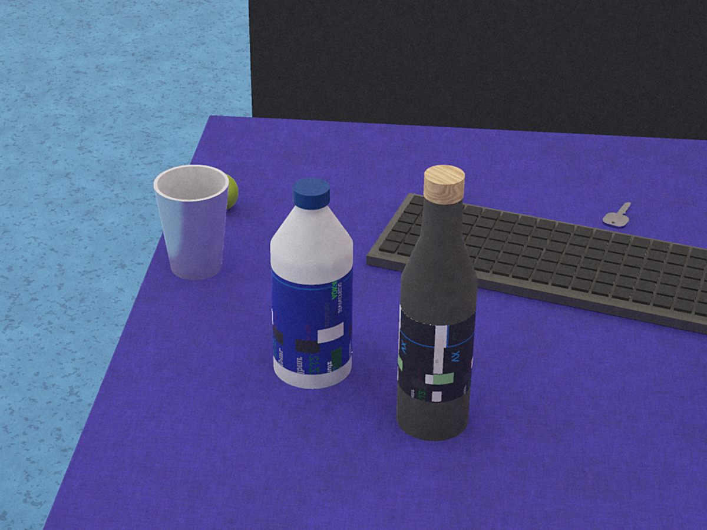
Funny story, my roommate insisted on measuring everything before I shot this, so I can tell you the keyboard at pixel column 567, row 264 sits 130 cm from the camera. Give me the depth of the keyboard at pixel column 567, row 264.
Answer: 130 cm.
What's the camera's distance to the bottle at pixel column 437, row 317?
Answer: 104.3 cm.
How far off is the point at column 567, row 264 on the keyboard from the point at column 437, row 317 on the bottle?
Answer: 29.4 cm.
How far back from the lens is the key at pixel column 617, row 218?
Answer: 139.7 cm.
